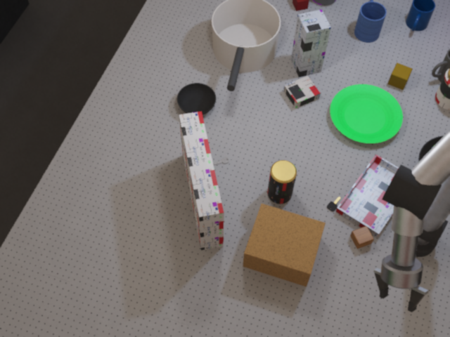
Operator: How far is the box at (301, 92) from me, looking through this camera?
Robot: It's roughly 1.8 meters from the lens.
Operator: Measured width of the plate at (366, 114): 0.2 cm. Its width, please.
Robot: 0.2 cm can't be right. It looks like about 0.2 meters.
